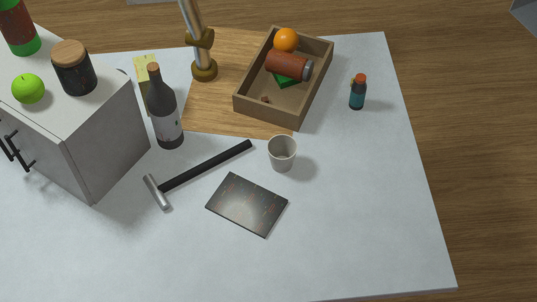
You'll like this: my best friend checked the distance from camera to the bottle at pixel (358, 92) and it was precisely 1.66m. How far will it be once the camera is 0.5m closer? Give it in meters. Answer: It works out to 1.16m.
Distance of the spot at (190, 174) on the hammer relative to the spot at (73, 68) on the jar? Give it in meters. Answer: 0.42m
